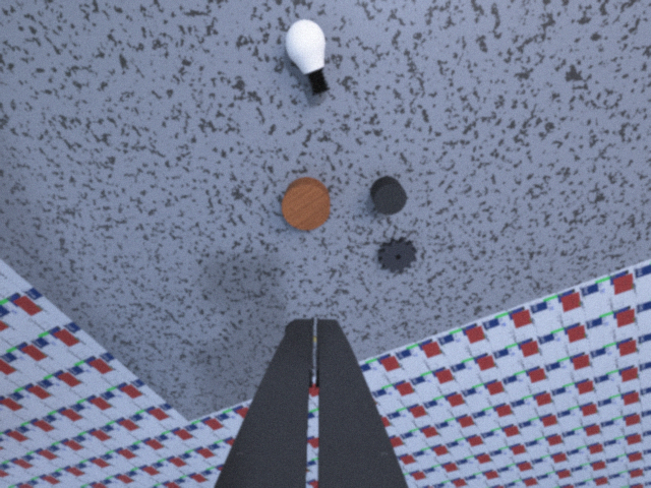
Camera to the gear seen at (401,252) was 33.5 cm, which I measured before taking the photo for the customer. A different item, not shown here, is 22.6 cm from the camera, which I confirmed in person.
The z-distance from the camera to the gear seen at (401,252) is 33.5 cm.
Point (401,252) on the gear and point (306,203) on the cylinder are 11.4 cm apart.
